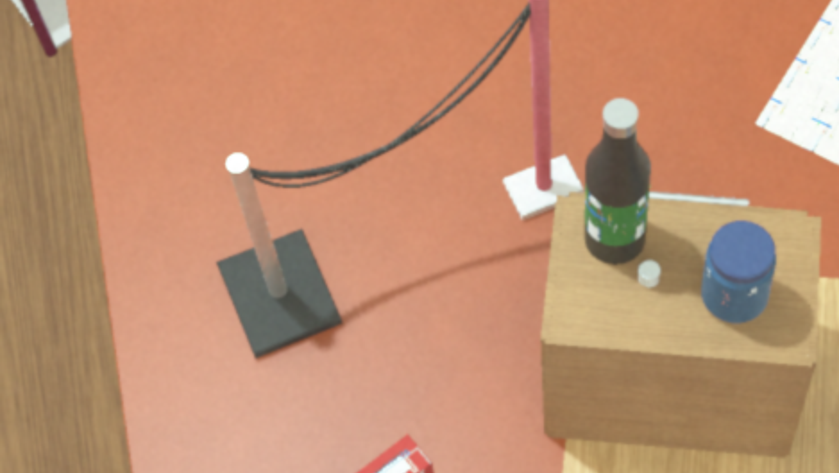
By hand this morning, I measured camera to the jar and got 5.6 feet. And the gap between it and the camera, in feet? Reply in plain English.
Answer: It's 5.6 feet away.
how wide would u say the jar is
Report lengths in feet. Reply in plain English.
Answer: 0.2 feet wide.
